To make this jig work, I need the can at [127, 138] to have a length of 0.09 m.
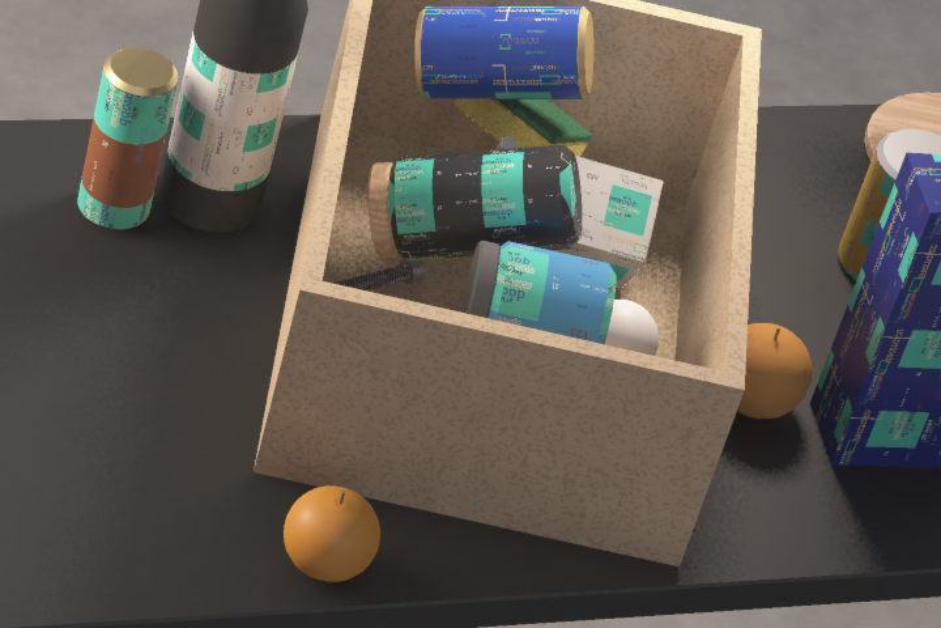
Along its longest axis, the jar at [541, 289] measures 0.1 m.
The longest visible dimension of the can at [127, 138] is 0.14 m.
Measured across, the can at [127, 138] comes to 0.05 m.
